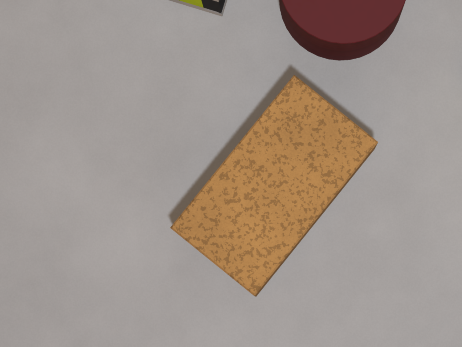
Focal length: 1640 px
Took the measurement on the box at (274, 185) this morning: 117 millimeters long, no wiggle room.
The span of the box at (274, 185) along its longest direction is 117 millimeters.
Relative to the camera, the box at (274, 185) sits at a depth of 977 millimeters.
